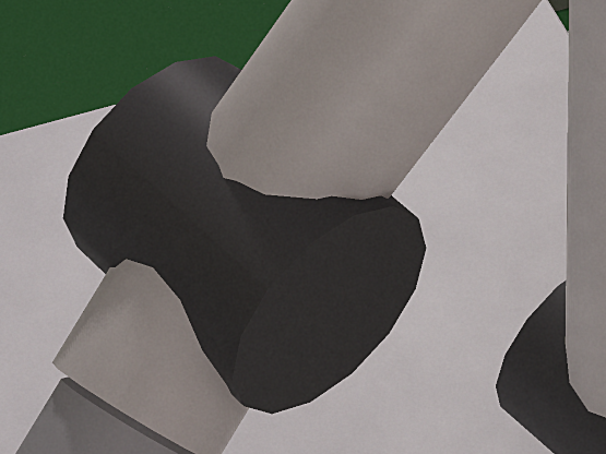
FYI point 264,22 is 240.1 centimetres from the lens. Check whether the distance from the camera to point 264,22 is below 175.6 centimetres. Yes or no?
no
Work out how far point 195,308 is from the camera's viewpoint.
about 70 centimetres
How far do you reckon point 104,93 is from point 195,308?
about 165.5 centimetres
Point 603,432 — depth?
about 89.5 centimetres
